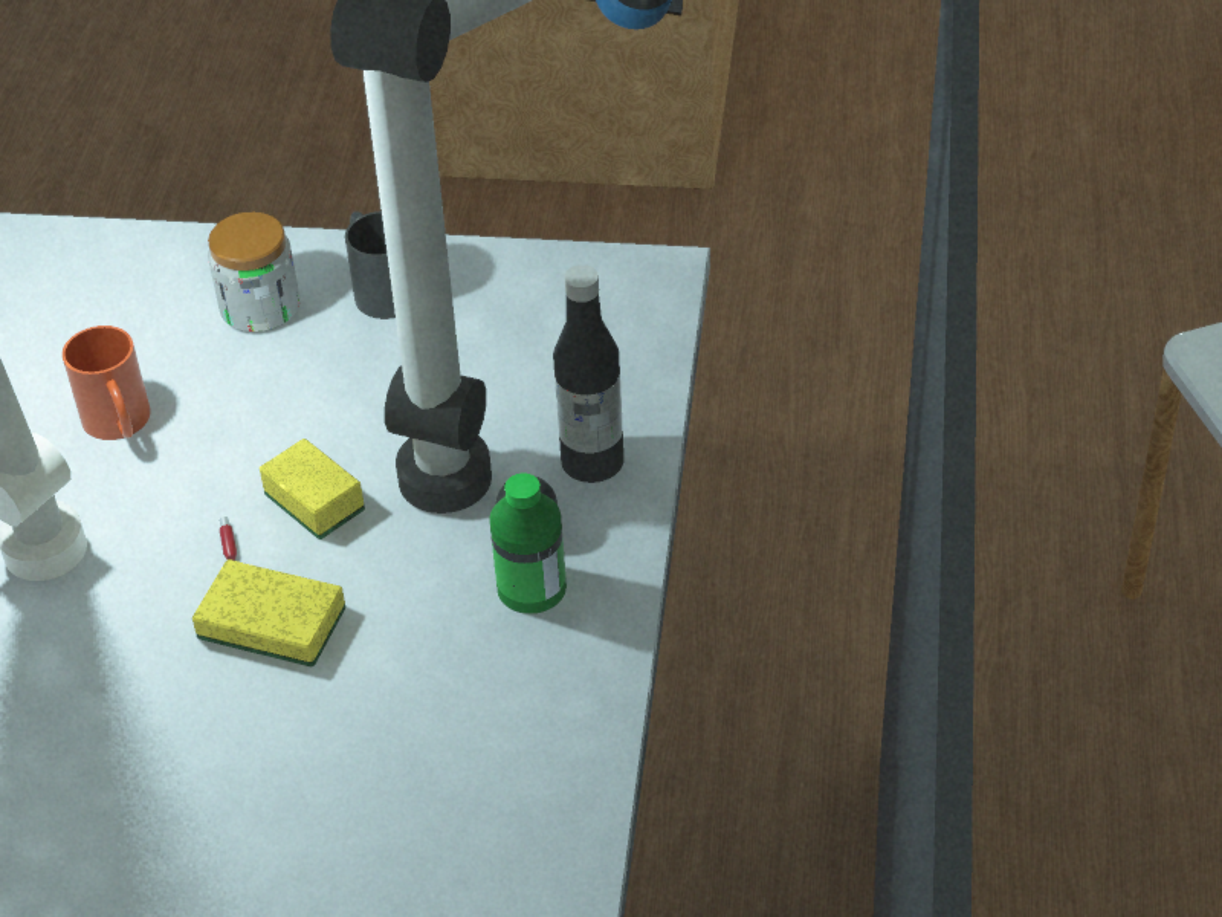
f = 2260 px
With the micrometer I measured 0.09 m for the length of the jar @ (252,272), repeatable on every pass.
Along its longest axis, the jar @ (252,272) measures 0.09 m.
